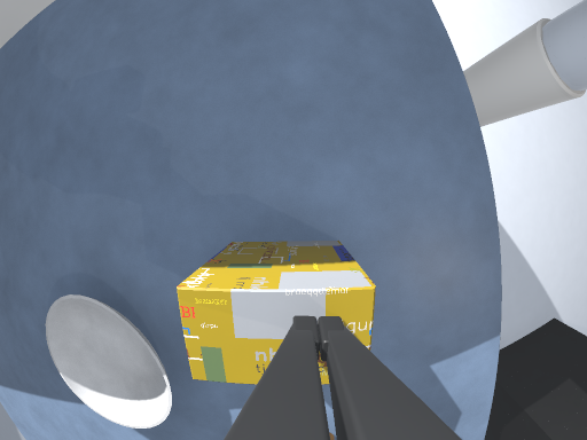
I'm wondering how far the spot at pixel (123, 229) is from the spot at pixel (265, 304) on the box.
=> 0.162 m.
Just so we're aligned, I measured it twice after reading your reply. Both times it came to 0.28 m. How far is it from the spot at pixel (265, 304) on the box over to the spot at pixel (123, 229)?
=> 0.28 m.
